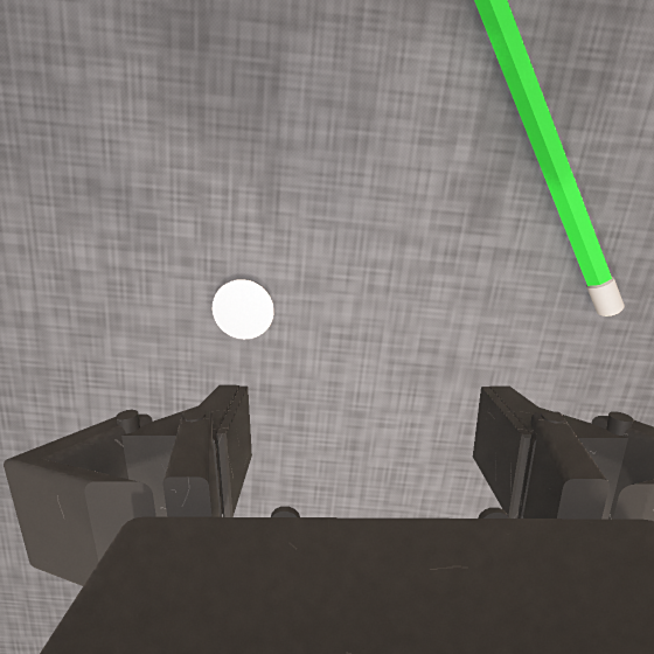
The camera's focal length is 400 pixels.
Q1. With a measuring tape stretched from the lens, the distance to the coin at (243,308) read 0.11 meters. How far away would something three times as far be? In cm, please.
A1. 33

